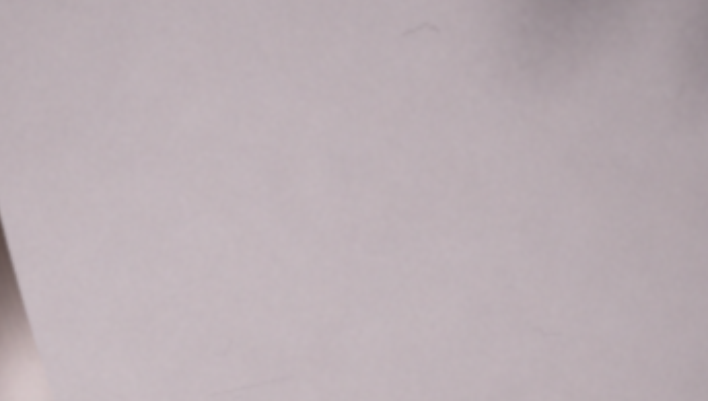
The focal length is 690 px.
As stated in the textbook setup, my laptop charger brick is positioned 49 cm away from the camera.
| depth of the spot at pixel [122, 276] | 15 cm |
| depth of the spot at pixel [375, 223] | 15 cm |
